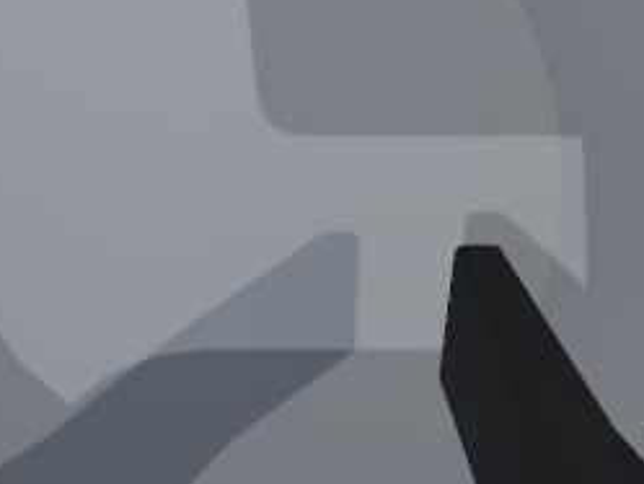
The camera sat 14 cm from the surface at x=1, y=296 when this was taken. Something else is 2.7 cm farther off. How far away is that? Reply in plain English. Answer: That comes to 16.7 cm.
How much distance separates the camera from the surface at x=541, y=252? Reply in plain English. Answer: The camera is separated from the surface at x=541, y=252 by 14.4 cm.
